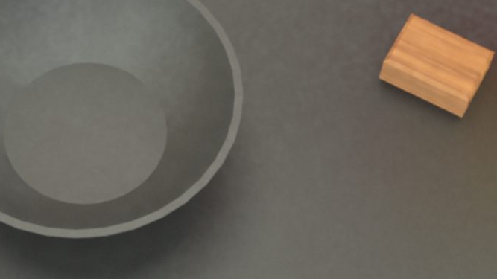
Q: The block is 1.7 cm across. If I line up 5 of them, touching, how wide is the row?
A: 8.5 cm
